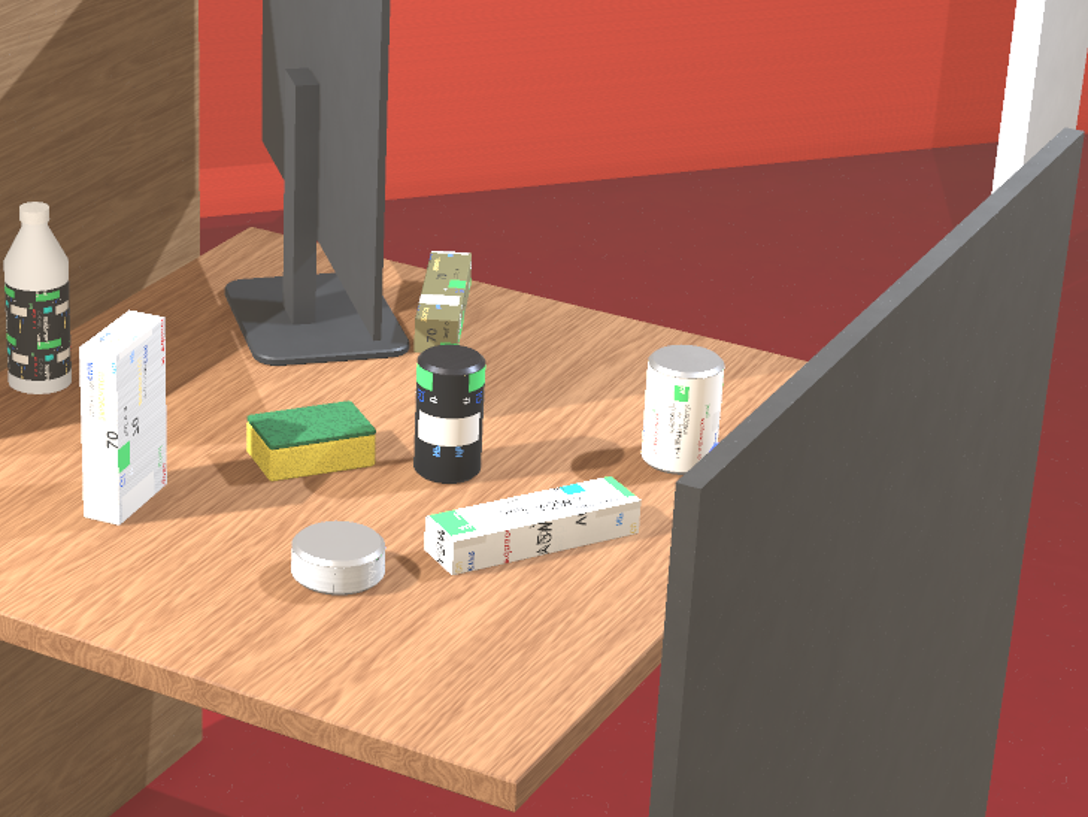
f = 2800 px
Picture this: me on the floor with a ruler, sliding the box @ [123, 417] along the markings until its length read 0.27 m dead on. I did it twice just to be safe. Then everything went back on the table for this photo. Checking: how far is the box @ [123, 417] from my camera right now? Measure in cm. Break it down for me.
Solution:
Physical span = 27.0 cm (from the question)
Edges: (122, 317), (124, 520)
Span in the image = √((124 - 122)² + (520 - 317)²) = 203 px
Depth = focal length · physical span / span in the image = 2800 · 27.0 / 203 = 372.4 cm
